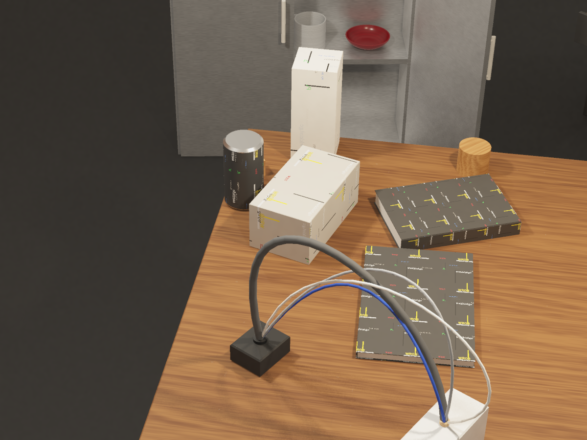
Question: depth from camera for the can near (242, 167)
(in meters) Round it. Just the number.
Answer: 1.9

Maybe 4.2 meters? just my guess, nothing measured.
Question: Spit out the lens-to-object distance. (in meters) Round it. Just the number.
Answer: 1.9

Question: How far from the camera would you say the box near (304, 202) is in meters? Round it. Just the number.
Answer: 1.9

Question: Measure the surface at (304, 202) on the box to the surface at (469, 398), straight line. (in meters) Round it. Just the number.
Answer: 0.5

